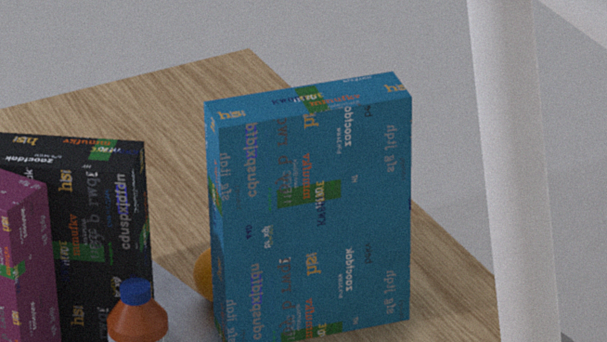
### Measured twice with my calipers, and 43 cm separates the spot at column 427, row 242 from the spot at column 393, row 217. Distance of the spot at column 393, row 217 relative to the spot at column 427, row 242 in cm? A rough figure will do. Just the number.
43

